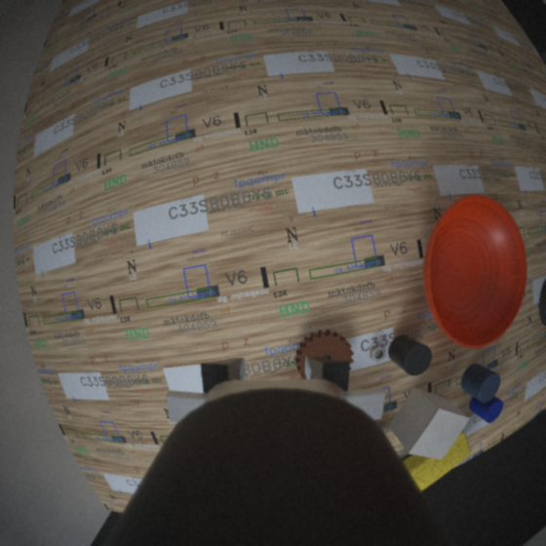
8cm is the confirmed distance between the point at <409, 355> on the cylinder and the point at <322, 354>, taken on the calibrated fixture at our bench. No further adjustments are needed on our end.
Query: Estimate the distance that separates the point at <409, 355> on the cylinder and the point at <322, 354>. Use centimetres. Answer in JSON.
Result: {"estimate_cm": 8}
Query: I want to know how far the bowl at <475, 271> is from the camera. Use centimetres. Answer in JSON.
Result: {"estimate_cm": 24}
